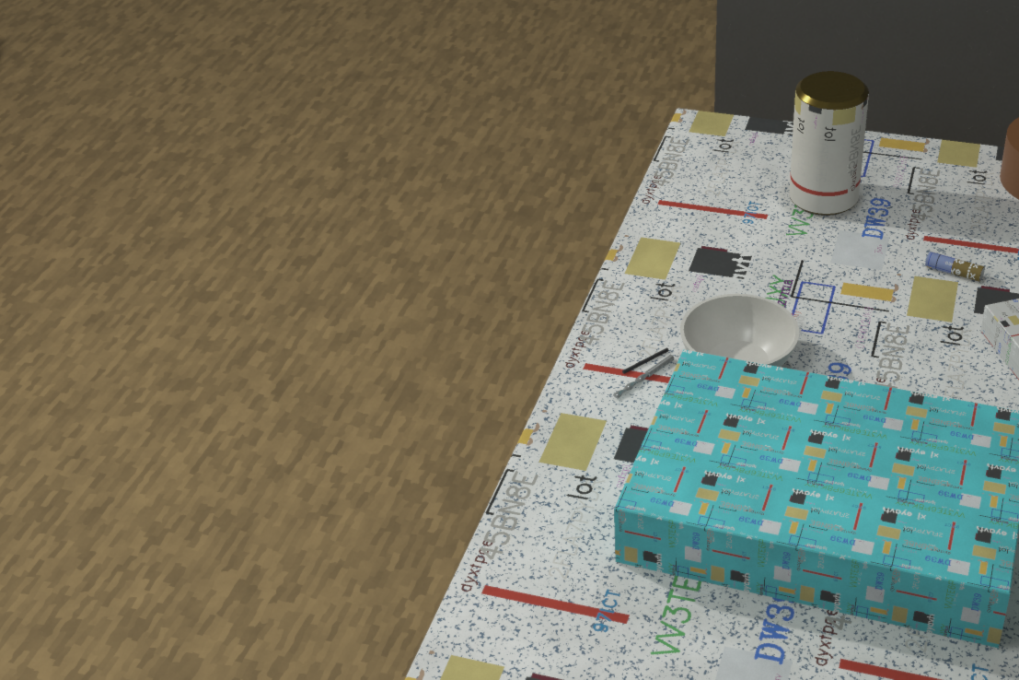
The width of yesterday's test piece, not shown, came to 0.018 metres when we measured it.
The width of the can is 0.06 metres.
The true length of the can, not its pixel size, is 0.13 metres.
